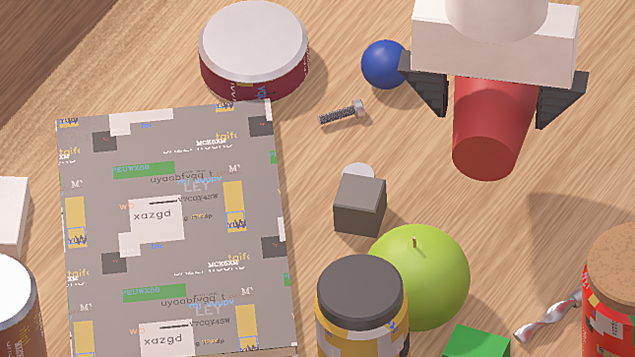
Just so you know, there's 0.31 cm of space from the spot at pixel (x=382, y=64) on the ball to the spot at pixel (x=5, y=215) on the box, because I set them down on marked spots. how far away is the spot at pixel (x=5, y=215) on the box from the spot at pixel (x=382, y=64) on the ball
0.31 cm can't be right. It looks like about 0.31 m.
